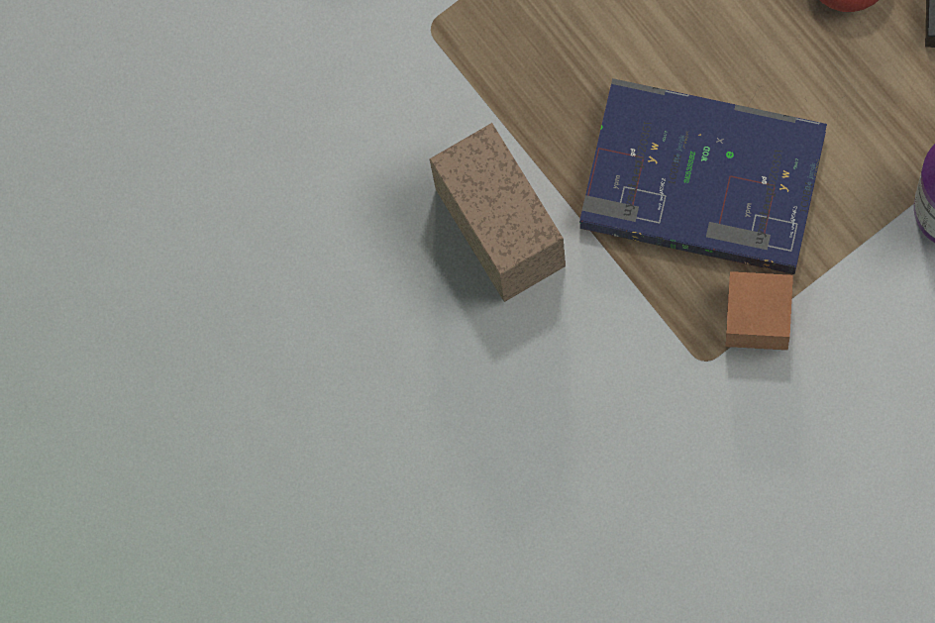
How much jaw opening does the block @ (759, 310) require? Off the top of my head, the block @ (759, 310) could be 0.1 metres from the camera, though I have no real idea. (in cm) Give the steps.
Depth ≈ 324.7 cm
Opposite edges: (728, 309), (790, 312)
Span in the image = √((790 − 728)² + (312 − 309)²) = 62 px
Focal length ≈ 4180 px
Real span = depth × span in the image ÷ focal length = 324.7 × 62 ÷ 4180 = 4.8 cm
